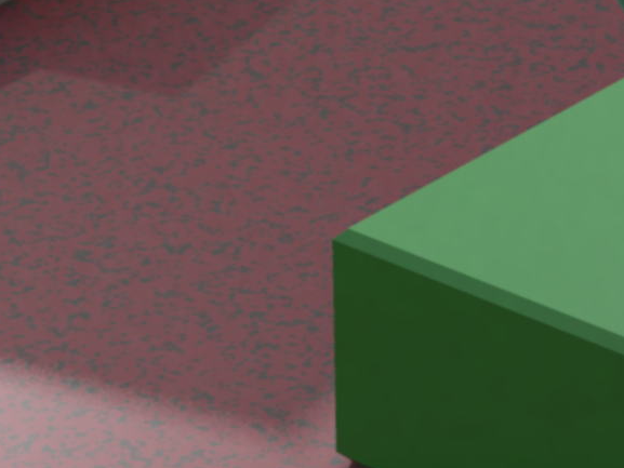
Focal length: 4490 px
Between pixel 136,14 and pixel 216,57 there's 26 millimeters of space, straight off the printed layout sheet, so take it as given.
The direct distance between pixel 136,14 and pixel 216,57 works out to 26 millimeters.
